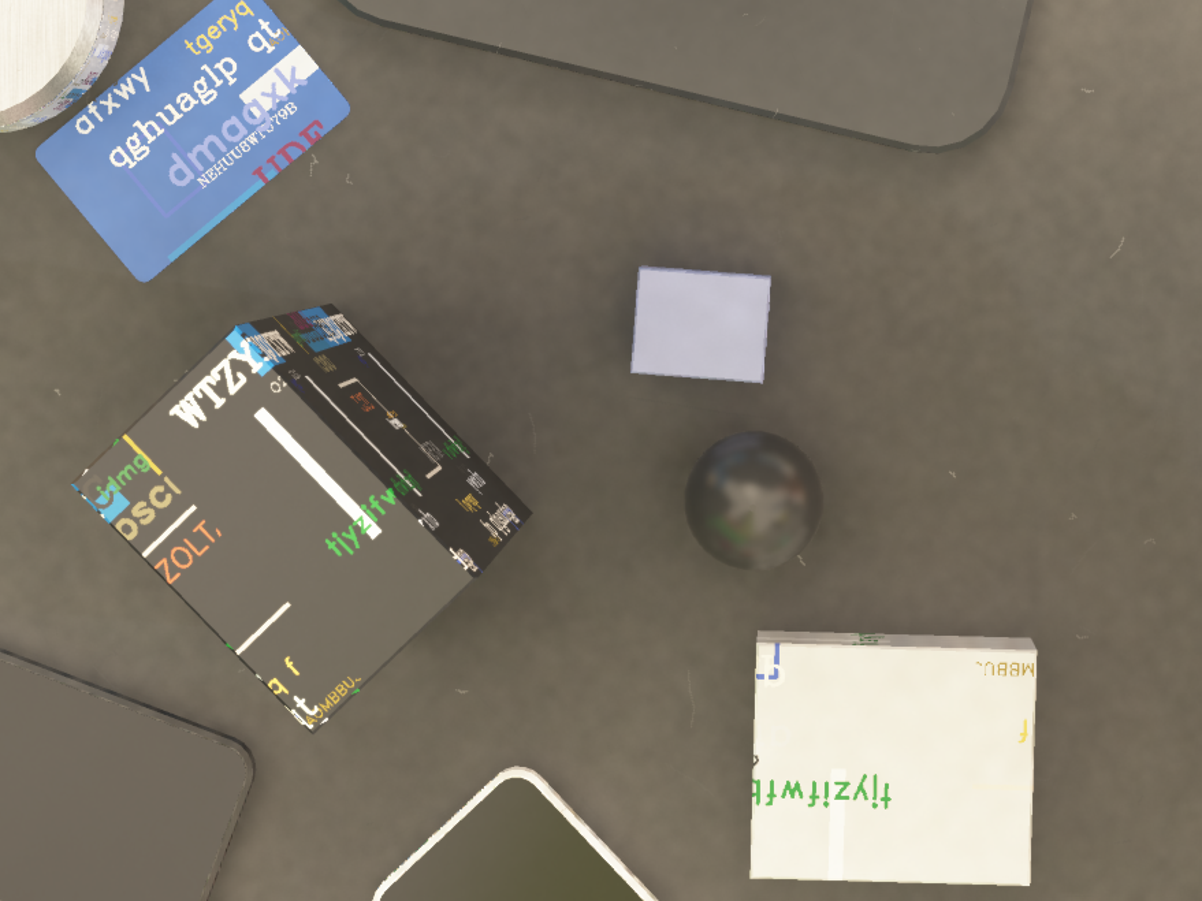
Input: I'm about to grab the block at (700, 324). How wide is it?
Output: I'd say 4 cm.
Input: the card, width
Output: Looks like 5.4 cm.
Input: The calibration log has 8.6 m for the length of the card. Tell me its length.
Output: Roughly 8.6 cm. The 8.6 m figure must have the wrong number or unit.
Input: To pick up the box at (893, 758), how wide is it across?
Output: It measures about 8.5 cm.
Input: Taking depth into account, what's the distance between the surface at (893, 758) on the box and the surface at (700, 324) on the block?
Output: ~14.4 cm
